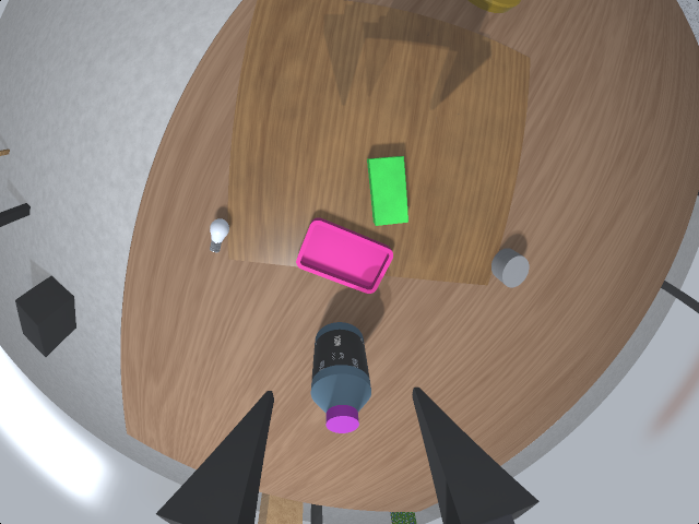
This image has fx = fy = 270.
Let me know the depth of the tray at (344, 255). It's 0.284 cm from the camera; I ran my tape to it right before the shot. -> Roughly 0.284m. The 0.284 cm figure must have the wrong number or unit.
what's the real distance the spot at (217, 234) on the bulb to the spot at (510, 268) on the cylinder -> 0.32m.
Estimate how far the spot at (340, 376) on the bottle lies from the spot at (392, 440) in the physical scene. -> 0.315m.
